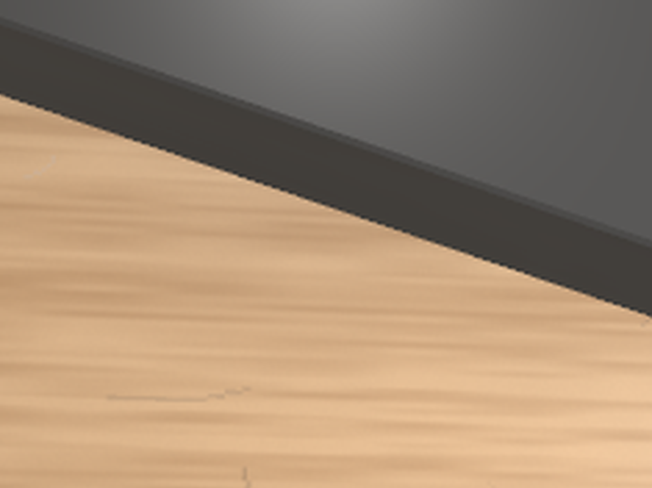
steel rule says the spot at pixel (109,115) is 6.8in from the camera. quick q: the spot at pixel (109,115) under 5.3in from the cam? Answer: no
